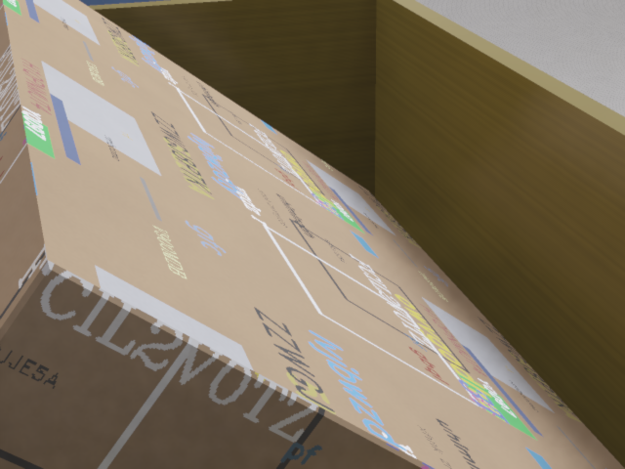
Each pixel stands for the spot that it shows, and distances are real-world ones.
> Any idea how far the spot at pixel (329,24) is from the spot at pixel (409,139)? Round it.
about 7 centimetres
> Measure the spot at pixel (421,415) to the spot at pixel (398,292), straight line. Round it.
about 11 centimetres
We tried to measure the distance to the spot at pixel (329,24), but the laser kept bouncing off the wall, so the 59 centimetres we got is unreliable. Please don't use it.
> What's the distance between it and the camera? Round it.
about 55 centimetres
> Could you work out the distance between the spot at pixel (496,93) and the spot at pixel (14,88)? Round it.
about 22 centimetres
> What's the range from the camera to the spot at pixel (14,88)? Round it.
about 26 centimetres
